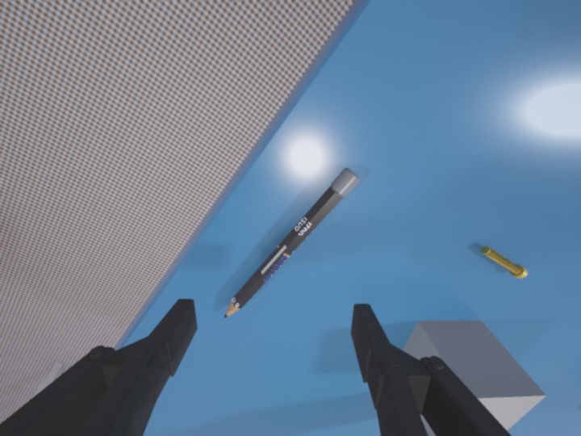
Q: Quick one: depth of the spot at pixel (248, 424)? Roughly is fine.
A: 28 centimeters
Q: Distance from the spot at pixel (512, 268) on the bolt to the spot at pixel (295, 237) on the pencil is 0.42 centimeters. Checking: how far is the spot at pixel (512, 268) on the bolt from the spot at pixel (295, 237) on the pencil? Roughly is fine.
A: It looks closer to 16 centimeters, so I'd double-check that 0.42 centimeters.
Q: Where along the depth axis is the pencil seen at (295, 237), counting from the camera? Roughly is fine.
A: 15 centimeters
